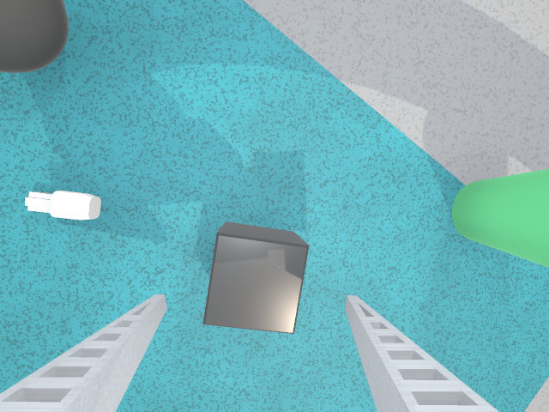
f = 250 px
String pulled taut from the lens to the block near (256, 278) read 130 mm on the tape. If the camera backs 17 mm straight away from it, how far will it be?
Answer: Going by the figure you gave, it's 147 mm.
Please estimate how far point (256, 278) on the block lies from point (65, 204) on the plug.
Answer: I get 124 mm.
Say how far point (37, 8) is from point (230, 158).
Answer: Straight line: 116 mm.
